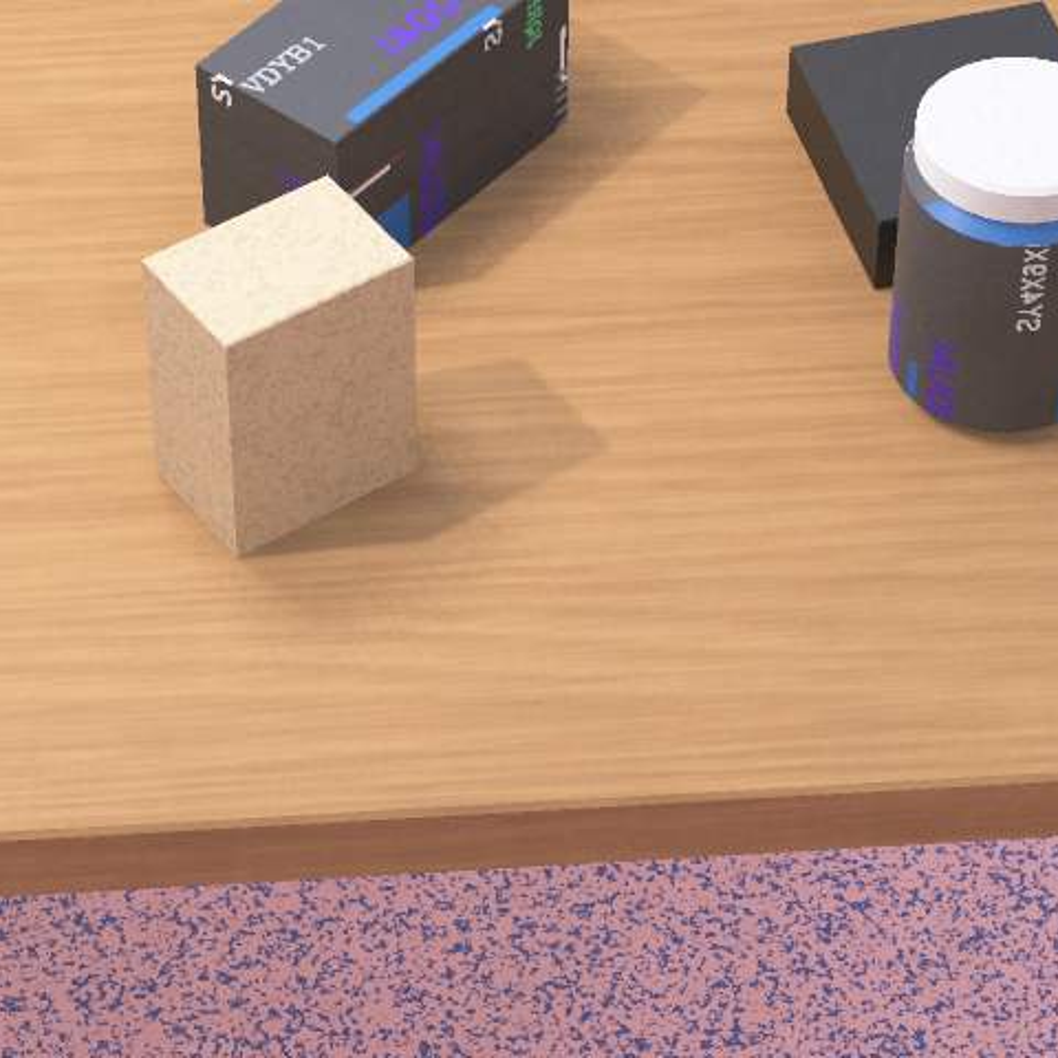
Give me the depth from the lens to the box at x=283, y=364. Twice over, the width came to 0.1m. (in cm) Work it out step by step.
Physical size ≈ 10.0 cm (as stated)
Opposite edges: (153, 425), (413, 305)
Apparent size = √((413 - 153)² + (425 - 305)²) = 286 px
Focal length ≈ 4740 px
Distance = focal length · physical size / apparent size = 4740 · 10.0 / 286 = 165.7 cm
